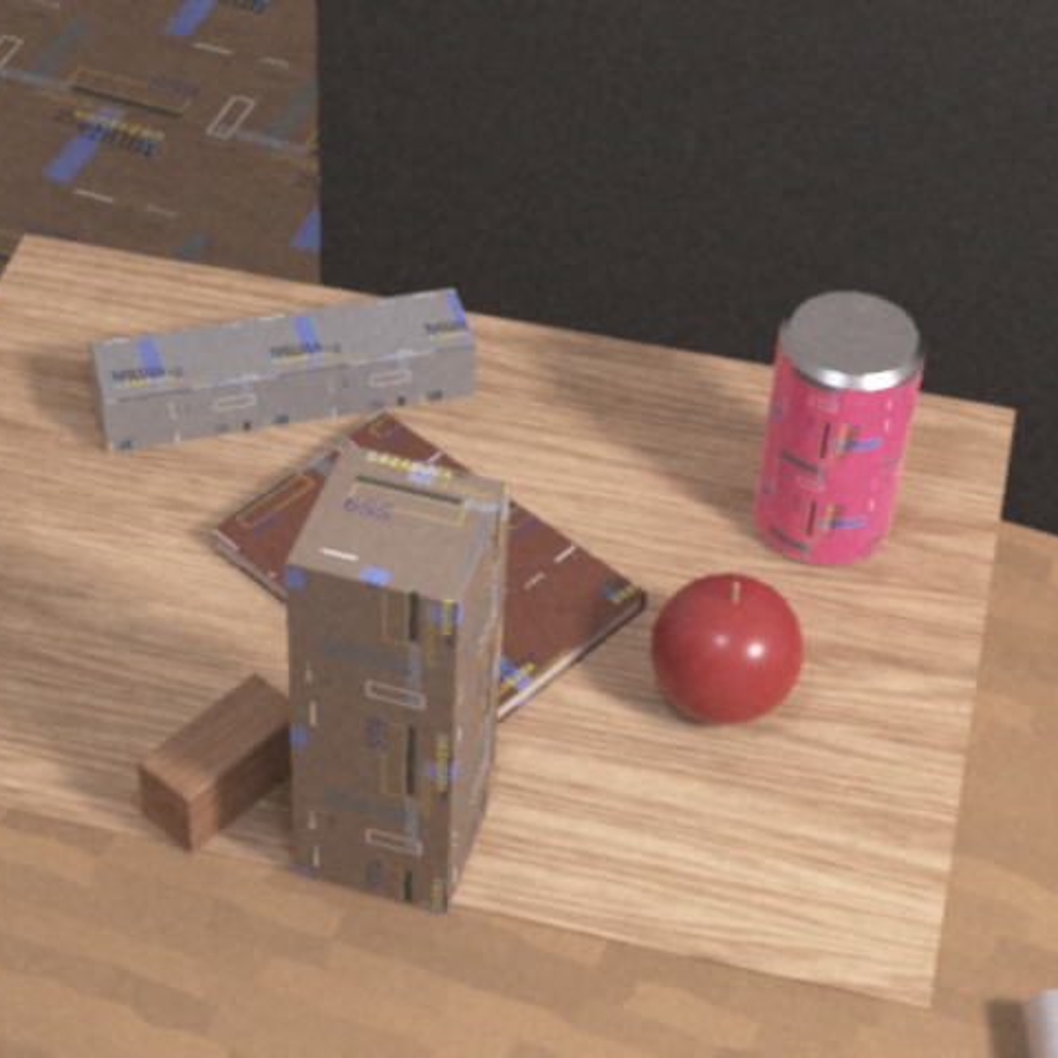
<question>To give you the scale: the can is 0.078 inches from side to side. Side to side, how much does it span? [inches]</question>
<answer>About 2.5 inches, going by the photo. Is 0.078 inches a typo?</answer>
